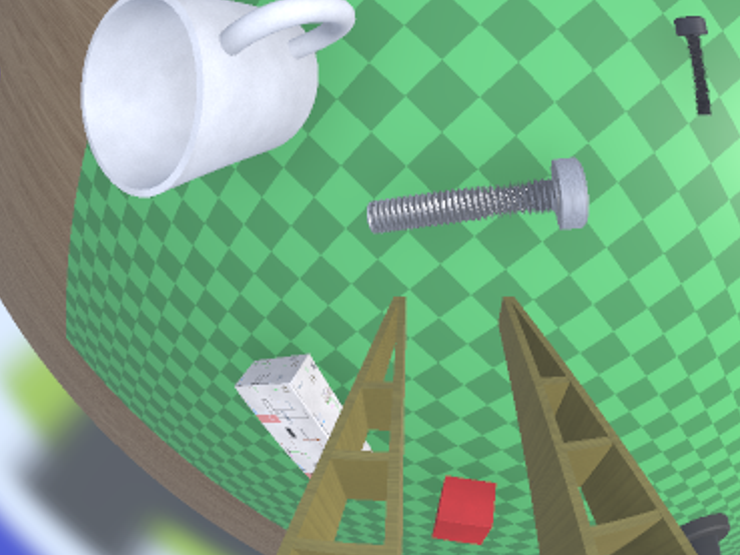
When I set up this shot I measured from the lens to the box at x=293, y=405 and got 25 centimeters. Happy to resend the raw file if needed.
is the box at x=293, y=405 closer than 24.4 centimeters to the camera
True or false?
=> False
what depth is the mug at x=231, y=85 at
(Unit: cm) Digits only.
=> 11.4
